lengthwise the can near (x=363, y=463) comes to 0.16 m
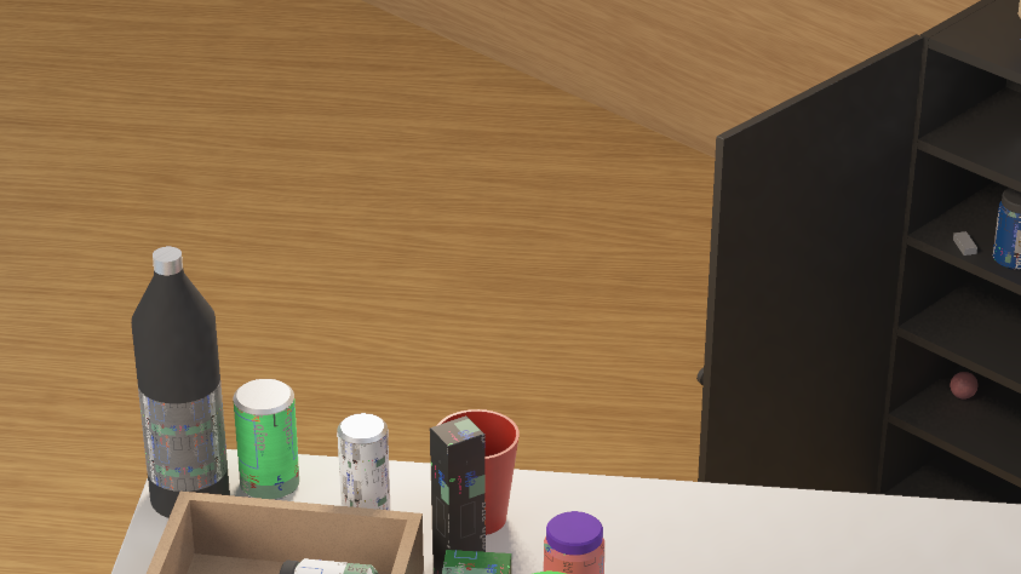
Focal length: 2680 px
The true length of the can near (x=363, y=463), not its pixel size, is 0.16 m.
